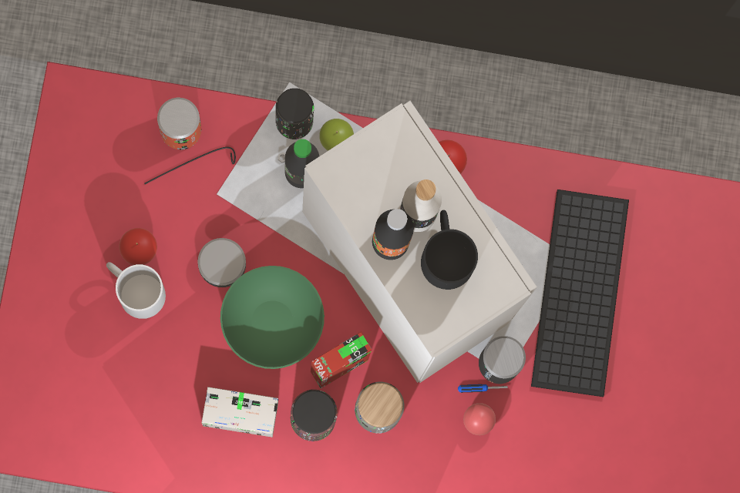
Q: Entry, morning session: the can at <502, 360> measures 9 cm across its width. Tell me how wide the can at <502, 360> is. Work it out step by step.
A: True size ≈ 9.0 cm, as given
Answer: 9.0 cm
